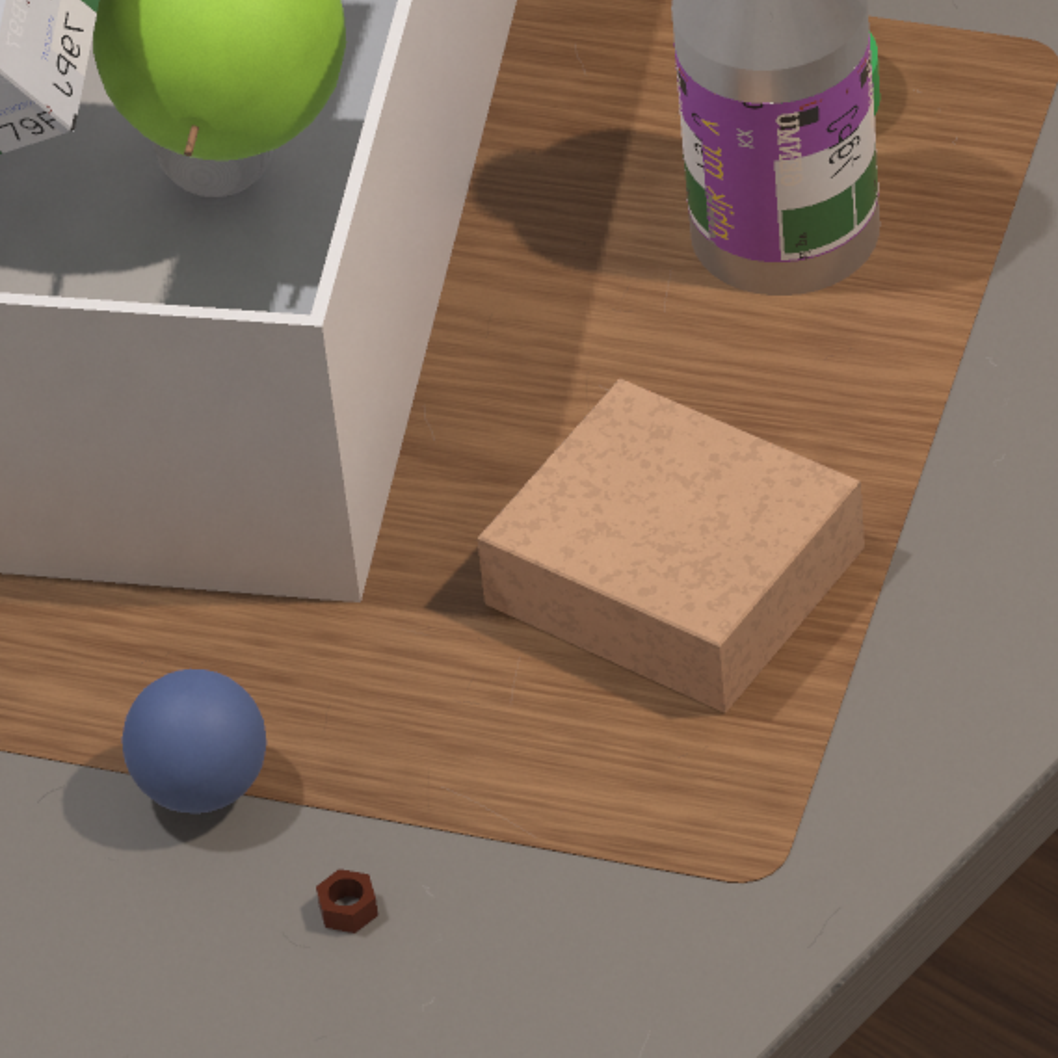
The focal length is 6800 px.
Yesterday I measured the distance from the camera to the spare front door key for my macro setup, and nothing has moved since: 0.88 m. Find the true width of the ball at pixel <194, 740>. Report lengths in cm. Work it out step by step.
Distance ≈ 200.4 cm
Edges: (123, 740), (264, 740)
Apparent size = 264 - 123 = 141 px
Physical size = distance × apparent size / focal length = 200.4 × 141 / 6800 = 4.2 cm
